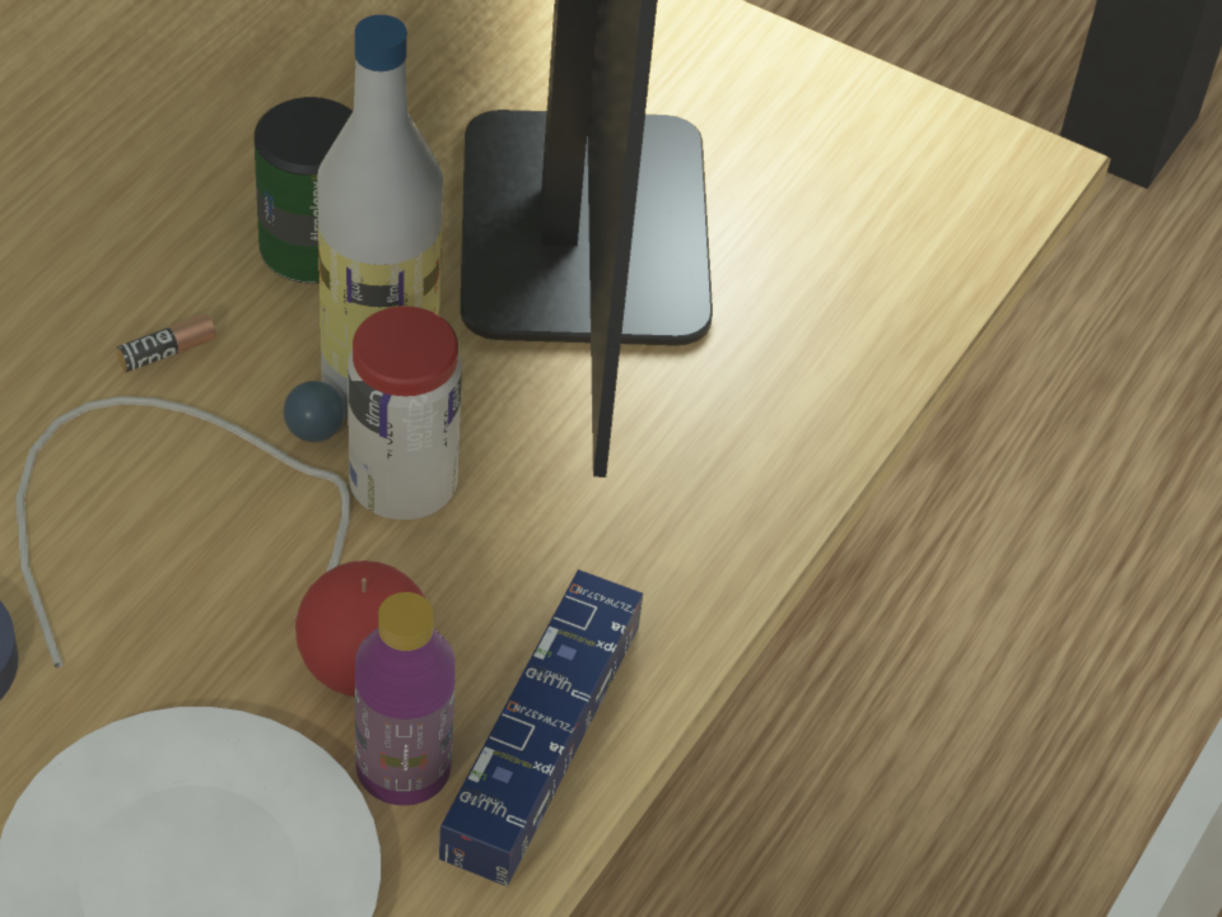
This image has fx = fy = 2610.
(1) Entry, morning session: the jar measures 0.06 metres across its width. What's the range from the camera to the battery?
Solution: around 1.54 metres
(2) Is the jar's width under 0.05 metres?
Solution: no
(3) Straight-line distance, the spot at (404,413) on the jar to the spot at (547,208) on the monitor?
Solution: around 0.24 metres
